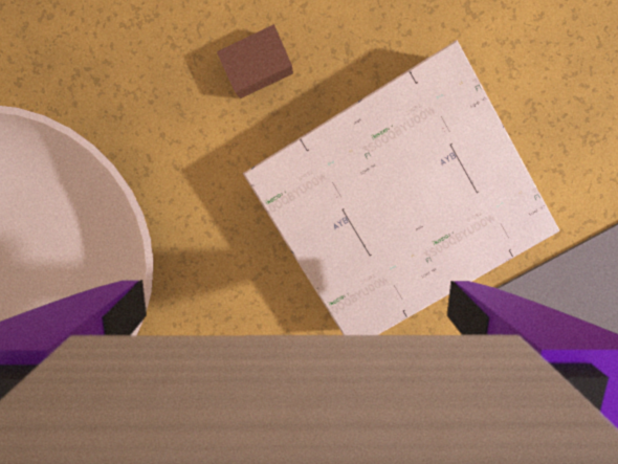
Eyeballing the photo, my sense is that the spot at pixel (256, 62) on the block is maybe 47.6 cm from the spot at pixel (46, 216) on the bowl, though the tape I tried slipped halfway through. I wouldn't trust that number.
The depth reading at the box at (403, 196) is 16.5 cm.
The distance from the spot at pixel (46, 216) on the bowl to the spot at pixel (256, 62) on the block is 13.1 cm.
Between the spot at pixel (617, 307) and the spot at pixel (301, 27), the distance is 21.5 cm.
